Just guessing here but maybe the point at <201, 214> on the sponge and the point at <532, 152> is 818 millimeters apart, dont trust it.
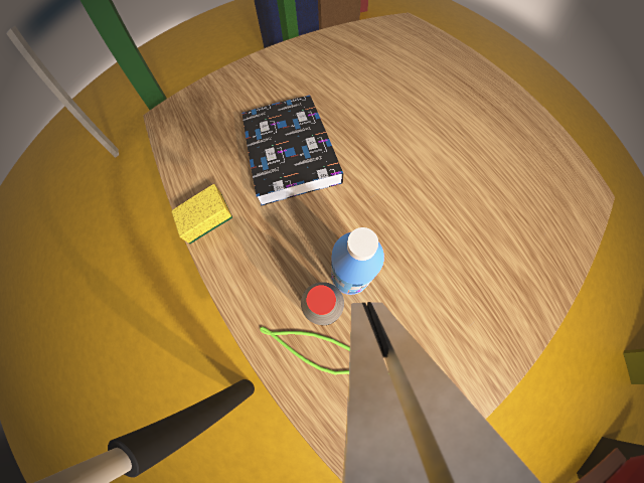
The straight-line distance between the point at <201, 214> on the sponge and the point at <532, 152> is 771 millimeters.
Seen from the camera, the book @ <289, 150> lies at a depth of 442 millimeters.
